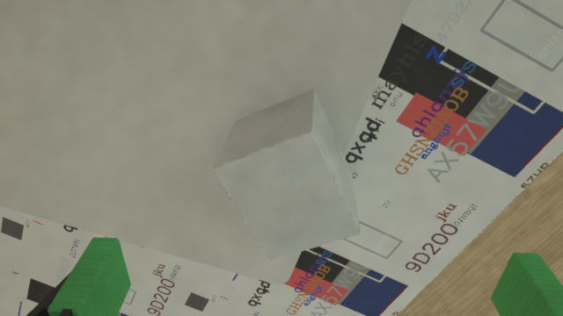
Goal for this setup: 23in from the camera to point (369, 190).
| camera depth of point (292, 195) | 8.3in |
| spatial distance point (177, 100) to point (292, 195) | 4.5in |
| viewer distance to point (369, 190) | 11.3in |
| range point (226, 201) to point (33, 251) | 8in |
